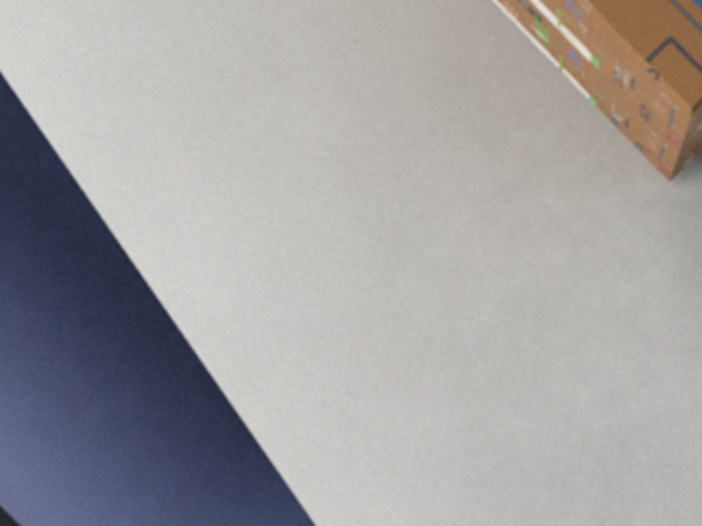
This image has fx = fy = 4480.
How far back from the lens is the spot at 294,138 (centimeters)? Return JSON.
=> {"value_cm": 87.2}
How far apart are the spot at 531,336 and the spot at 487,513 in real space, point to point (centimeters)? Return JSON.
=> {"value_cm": 3.5}
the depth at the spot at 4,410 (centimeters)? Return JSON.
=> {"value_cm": 130.5}
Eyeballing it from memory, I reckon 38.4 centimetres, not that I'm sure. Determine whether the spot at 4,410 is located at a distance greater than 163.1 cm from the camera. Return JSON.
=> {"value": false}
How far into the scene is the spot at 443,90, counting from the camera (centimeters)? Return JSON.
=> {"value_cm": 87.1}
